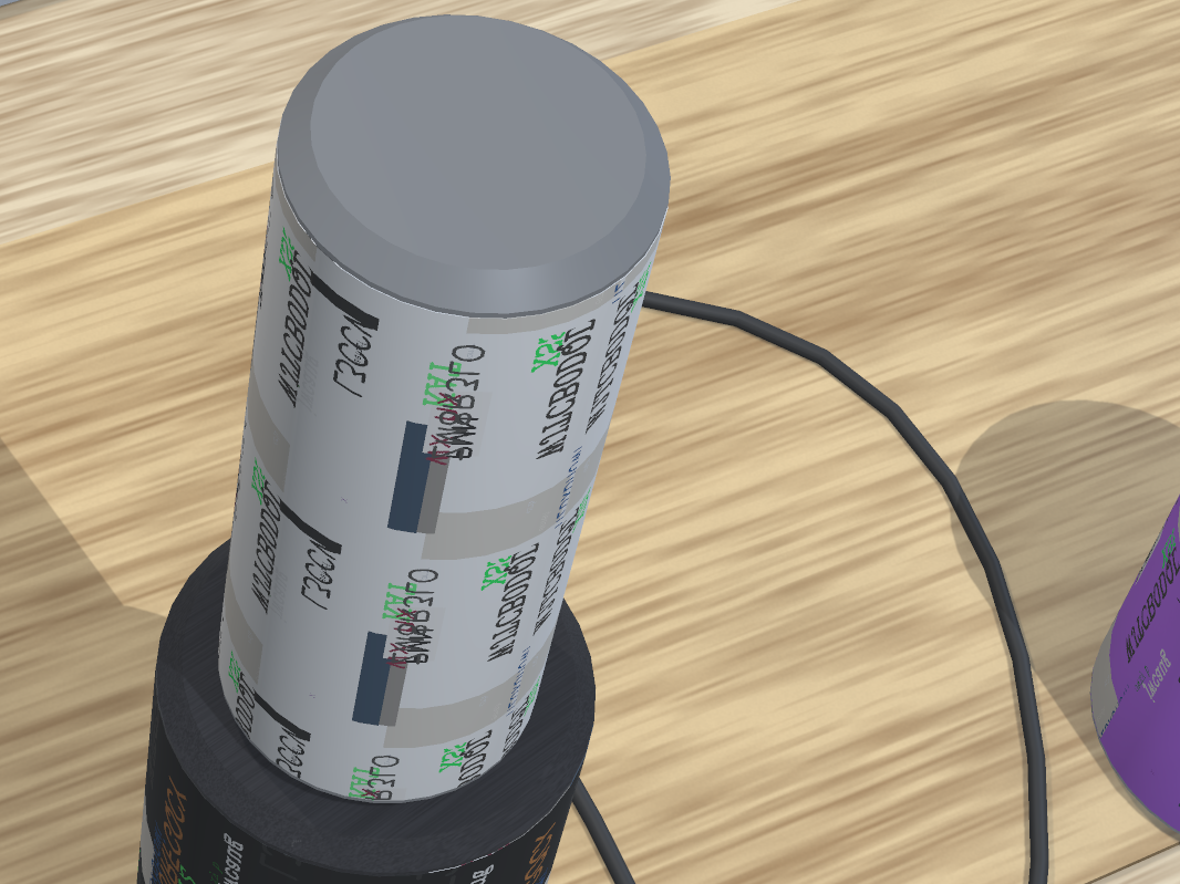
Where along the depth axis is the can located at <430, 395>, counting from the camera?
Approximately 42.7 cm.
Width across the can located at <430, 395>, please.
Looks like 5.2 cm.
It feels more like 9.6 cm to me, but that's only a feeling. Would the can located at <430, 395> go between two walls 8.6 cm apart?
Yep
